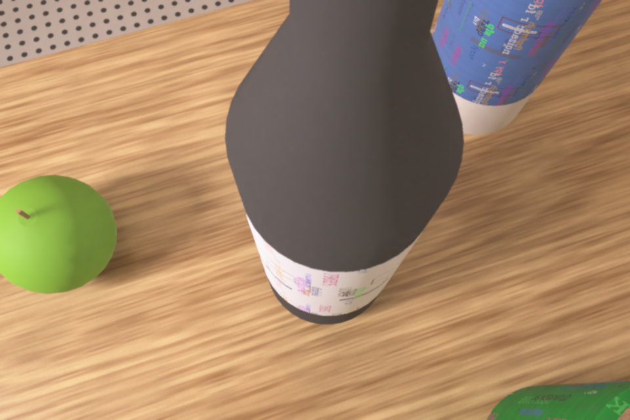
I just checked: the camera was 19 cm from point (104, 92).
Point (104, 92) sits 19 cm from the camera.
